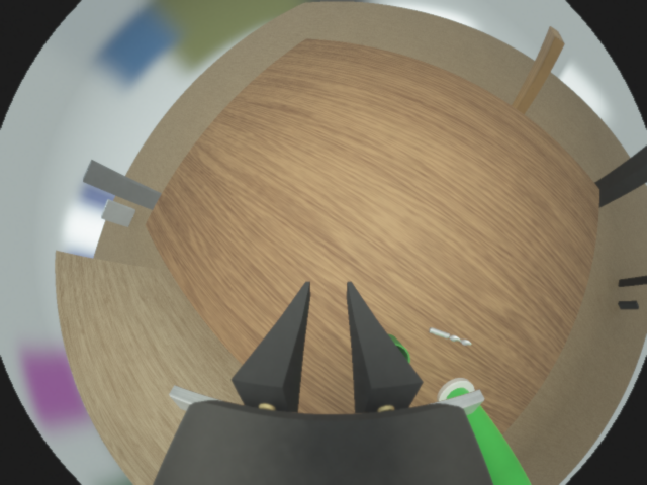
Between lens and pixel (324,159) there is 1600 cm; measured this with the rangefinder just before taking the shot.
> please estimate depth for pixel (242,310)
~49.2 cm
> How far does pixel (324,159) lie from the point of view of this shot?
That 1600 cm doesn't fit this picture. I'd estimate 51.9 cm.
